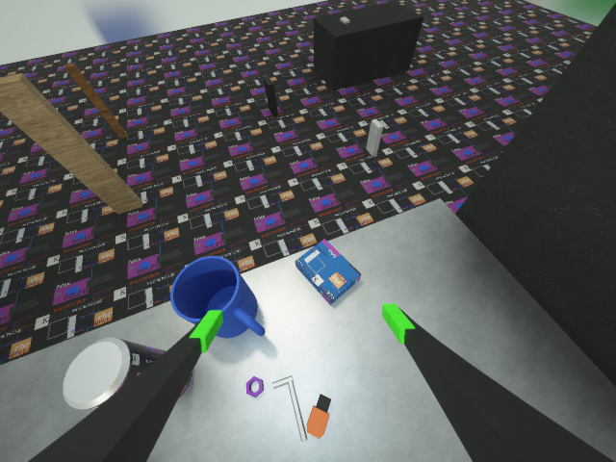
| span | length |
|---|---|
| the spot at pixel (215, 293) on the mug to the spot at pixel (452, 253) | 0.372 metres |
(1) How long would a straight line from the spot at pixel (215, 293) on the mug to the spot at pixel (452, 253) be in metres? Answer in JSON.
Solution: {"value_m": 0.372}
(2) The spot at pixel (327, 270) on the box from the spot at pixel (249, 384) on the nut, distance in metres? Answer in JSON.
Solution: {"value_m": 0.173}
